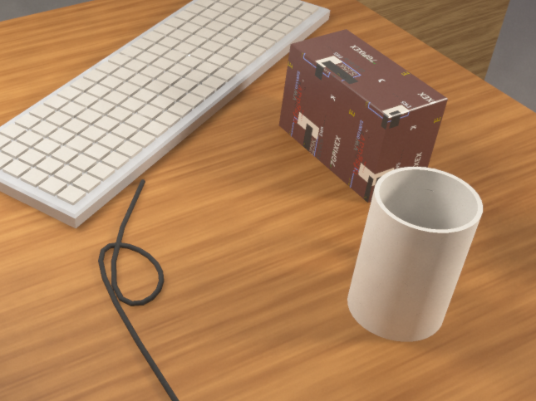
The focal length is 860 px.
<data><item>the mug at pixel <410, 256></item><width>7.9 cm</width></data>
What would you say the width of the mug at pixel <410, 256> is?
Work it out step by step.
Actual size ≈ 7.9 cm (your figure)
Answer: 7.9 cm
